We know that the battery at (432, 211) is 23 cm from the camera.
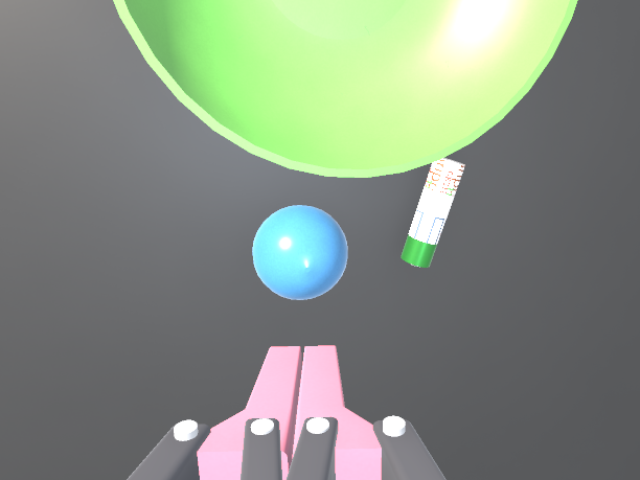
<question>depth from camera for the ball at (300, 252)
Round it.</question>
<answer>20 cm from the camera.</answer>
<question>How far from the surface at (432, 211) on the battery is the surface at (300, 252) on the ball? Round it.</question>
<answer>7 cm</answer>
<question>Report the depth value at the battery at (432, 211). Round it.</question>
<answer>The camera is 23 cm from the battery at (432, 211).</answer>
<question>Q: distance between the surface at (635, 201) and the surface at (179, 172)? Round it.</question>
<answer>It comes to 23 cm.</answer>
